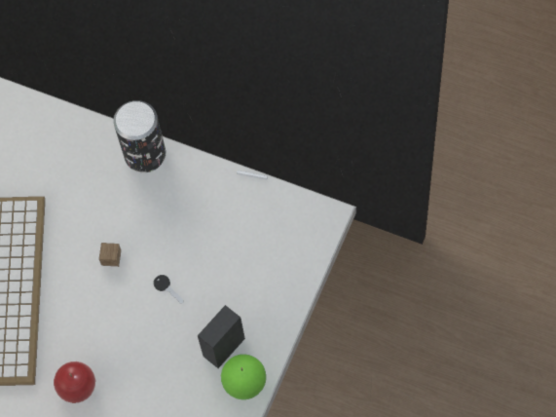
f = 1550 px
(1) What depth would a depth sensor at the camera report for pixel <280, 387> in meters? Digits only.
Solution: 3.22
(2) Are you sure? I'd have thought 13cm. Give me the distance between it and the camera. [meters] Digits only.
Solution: 3.22
